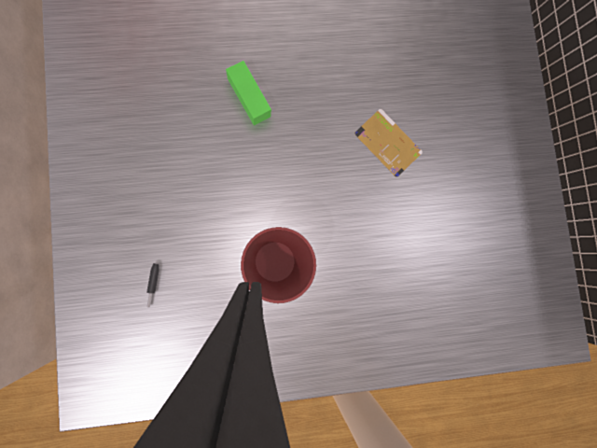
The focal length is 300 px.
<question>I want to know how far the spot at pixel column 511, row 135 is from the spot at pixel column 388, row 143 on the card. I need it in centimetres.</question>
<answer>18.3 cm</answer>
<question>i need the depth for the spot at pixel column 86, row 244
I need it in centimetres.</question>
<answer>36.3 cm</answer>
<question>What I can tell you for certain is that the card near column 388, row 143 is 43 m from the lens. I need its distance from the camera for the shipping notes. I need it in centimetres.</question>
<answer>I think there's been a mix-up: it looks like 42.8 cm, not 43 m.</answer>
